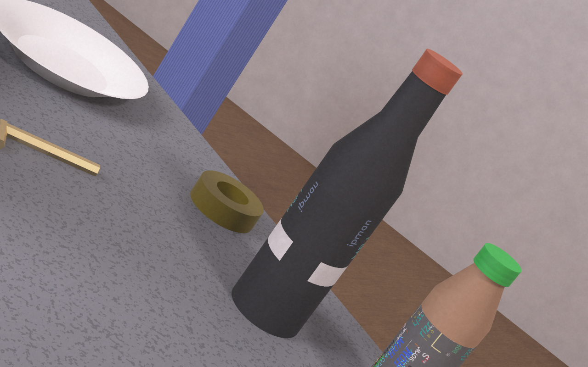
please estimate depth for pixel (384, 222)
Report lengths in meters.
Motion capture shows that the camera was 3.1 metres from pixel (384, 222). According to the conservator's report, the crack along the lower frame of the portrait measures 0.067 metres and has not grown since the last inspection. In camera coordinates, pixel (384, 222) has a depth of 3.1 m.
